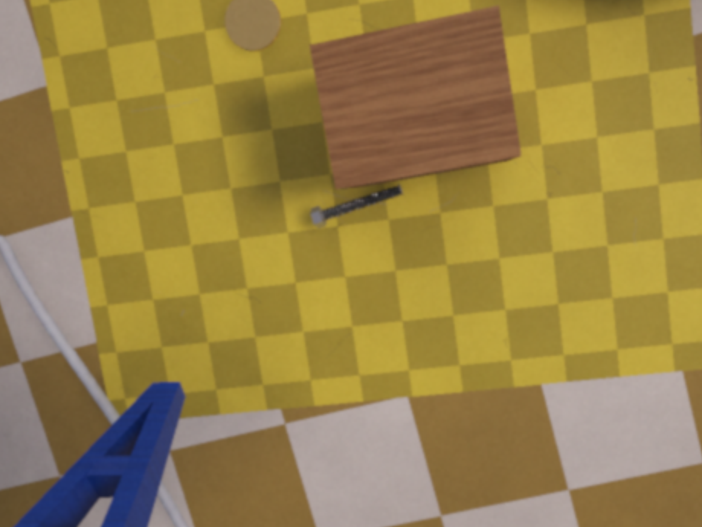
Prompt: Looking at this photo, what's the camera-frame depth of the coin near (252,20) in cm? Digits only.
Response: 23.9

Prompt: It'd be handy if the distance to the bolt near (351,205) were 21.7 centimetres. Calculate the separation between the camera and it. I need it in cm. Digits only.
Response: 23.8

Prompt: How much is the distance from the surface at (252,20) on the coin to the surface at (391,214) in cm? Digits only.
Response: 9.7

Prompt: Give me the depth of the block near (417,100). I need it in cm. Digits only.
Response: 18.3

